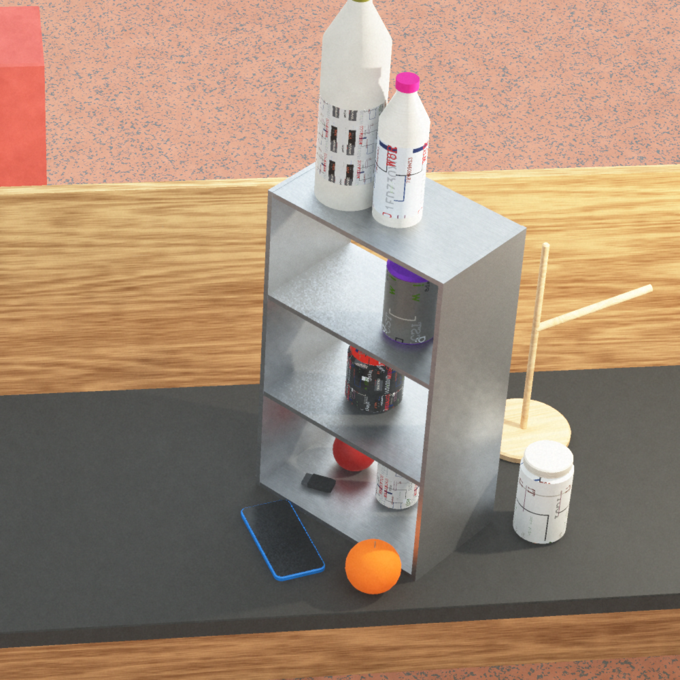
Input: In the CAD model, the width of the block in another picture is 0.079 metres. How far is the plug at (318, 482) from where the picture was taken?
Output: Roughly 3.65 metres.
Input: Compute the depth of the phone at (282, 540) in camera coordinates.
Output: Roughly 3.56 metres.
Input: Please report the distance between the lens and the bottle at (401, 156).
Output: Roughly 3.24 metres.
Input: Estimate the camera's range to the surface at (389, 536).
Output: Roughly 3.58 metres.
